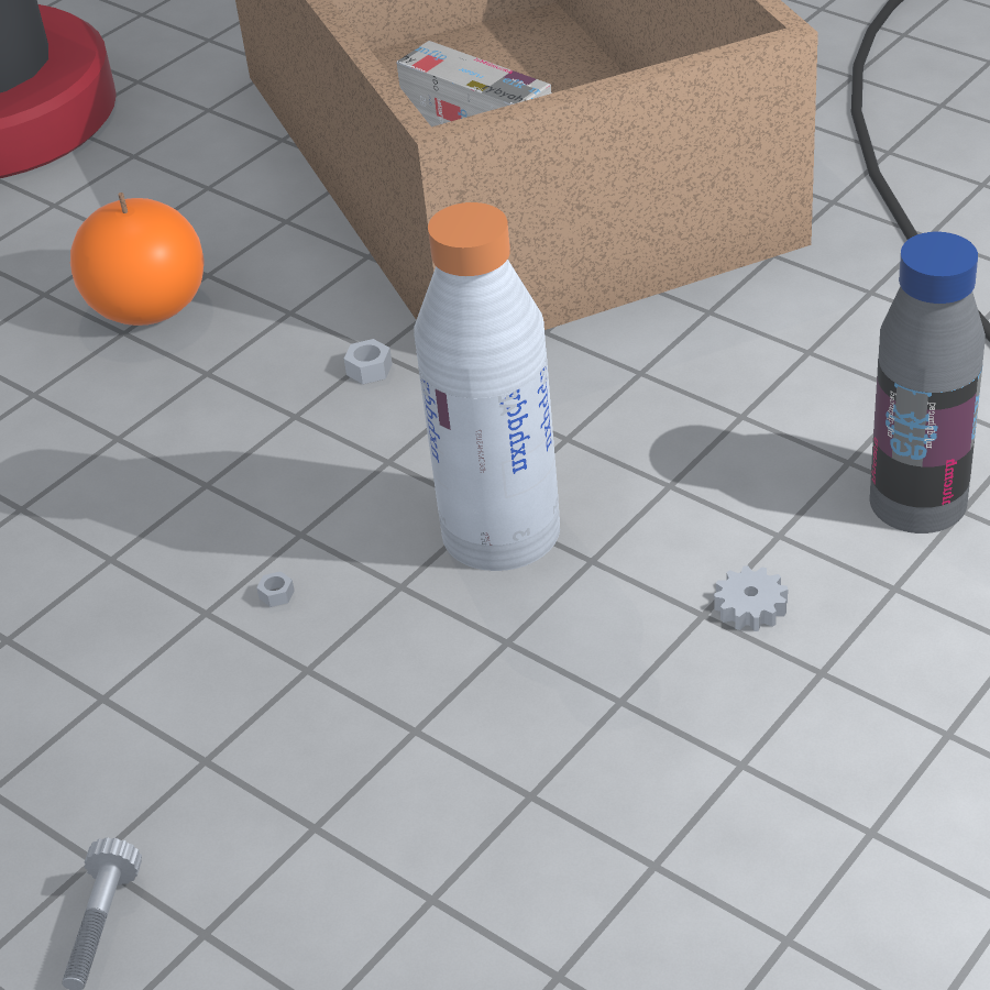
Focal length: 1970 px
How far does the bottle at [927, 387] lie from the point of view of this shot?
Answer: about 0.784 m
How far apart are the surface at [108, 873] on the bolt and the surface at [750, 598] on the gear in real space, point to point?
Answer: about 0.27 m
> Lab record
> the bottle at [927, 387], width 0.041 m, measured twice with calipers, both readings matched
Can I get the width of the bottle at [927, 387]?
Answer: 0.041 m
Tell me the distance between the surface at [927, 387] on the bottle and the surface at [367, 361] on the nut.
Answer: about 0.279 m
